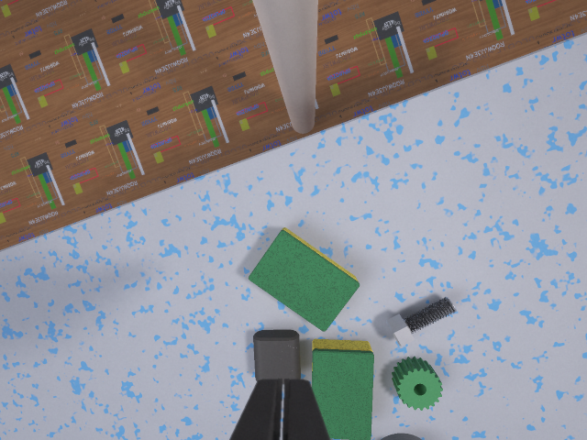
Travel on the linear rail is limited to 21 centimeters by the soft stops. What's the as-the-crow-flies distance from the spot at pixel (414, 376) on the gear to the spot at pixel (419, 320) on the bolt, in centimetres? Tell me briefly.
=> Somewhere around 5.2 centimeters.
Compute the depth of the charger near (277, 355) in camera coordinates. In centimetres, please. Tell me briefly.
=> 28.3 centimeters or so.
